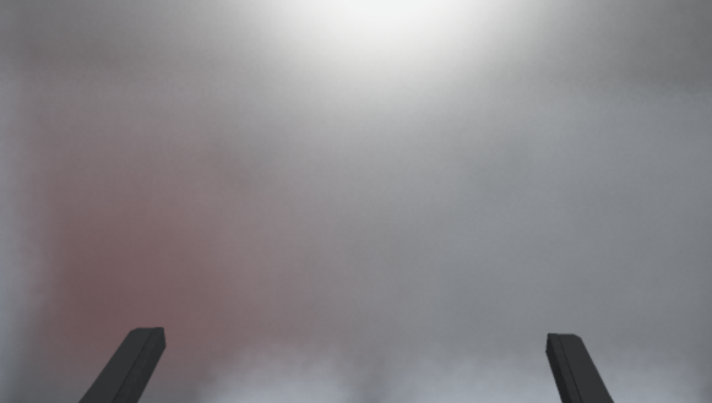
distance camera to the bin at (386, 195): 18 cm
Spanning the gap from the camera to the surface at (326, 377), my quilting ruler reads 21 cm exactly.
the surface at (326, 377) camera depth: 21 cm
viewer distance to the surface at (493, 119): 18 cm
